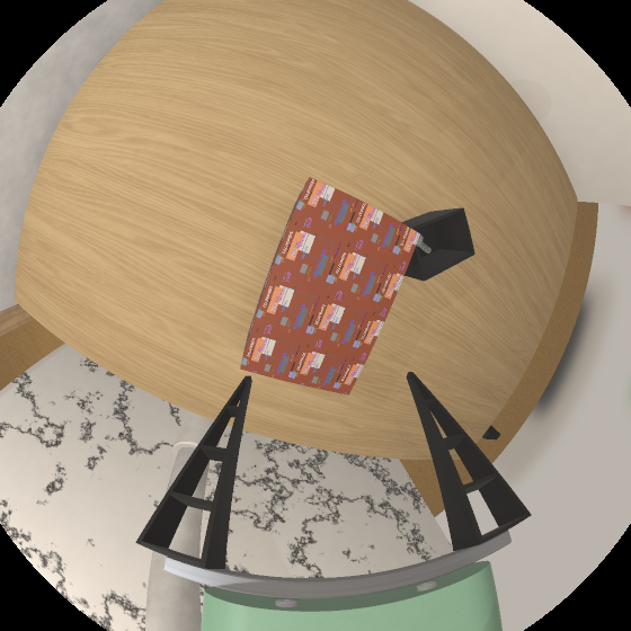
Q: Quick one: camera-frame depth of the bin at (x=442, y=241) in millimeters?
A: I'd estimate 321 millimeters.
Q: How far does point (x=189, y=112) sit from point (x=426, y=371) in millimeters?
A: Approximately 588 millimeters.
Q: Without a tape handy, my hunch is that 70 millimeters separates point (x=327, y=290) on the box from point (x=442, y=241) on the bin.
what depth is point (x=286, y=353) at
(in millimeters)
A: Roughly 234 millimeters.
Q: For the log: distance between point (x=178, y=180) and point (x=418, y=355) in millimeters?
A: It comes to 470 millimeters.
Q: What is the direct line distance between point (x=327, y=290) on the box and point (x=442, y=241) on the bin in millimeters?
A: It's about 232 millimeters.
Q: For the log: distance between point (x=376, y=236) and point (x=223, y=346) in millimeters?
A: Roughly 251 millimeters.
